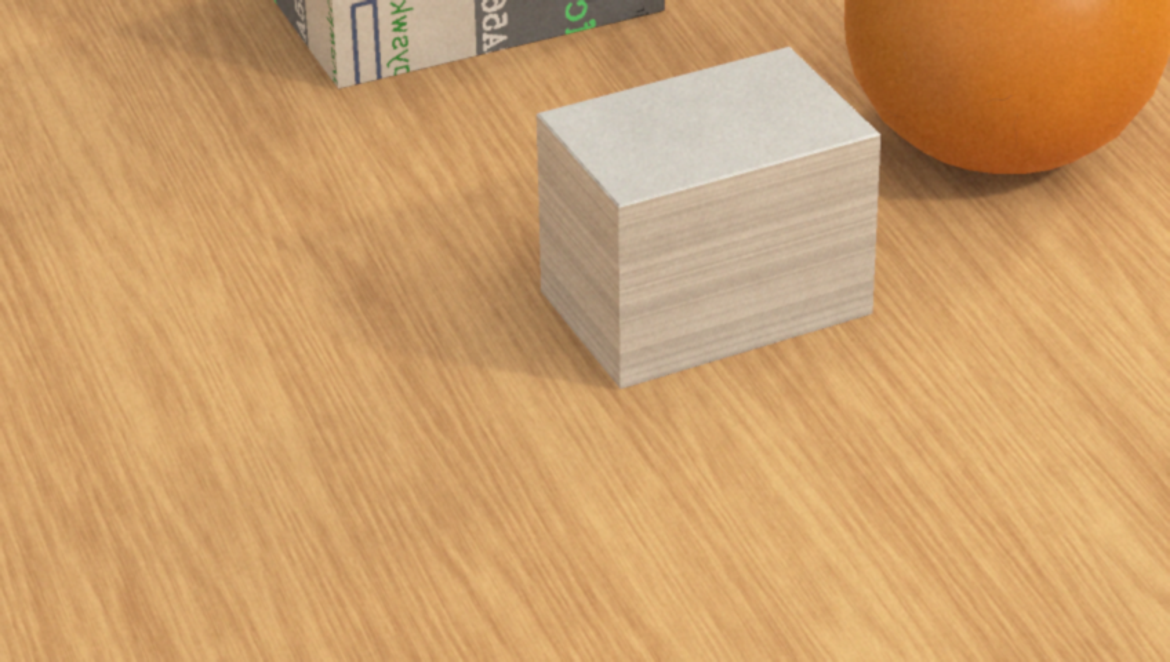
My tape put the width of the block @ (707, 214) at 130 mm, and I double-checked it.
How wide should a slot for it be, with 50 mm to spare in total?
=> That would be 180 mm.
